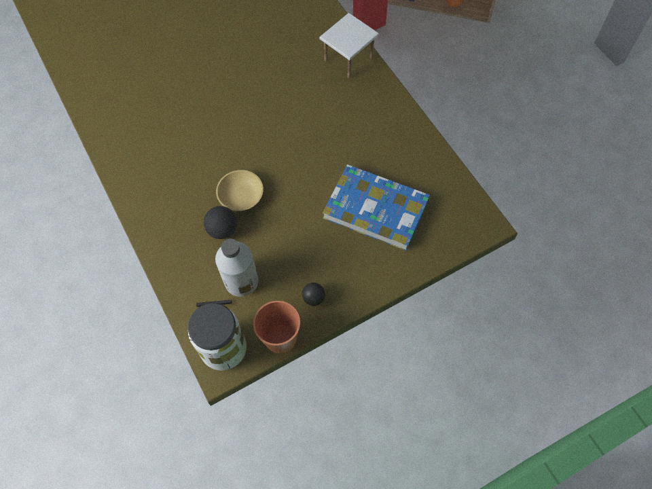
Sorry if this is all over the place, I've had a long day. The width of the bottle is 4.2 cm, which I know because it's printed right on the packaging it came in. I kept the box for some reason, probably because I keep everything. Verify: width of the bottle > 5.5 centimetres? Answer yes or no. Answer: no
